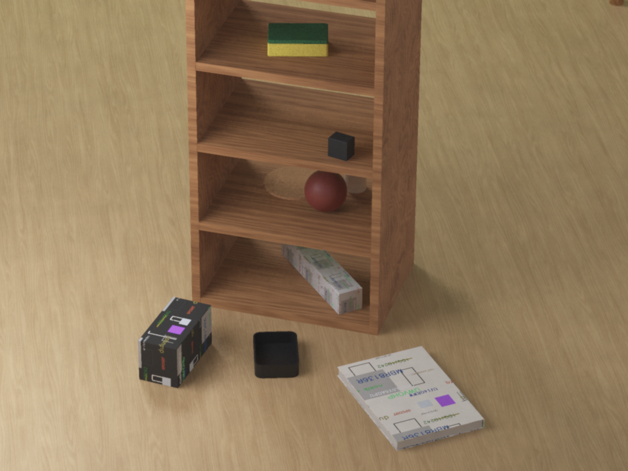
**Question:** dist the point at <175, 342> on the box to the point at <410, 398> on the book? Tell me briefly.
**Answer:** Around 1.2 ft.

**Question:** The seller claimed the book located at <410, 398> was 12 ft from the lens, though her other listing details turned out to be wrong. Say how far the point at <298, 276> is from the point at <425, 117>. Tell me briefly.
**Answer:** About 1.9 ft apart.

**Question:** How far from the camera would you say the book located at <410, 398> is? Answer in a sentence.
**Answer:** The camera is 12.6 ft from the book located at <410, 398>.

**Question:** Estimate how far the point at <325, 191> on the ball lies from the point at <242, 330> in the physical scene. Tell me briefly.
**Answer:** About 0.8 ft apart.

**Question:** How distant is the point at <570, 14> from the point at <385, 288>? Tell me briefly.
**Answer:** Just about 3.7 ft.

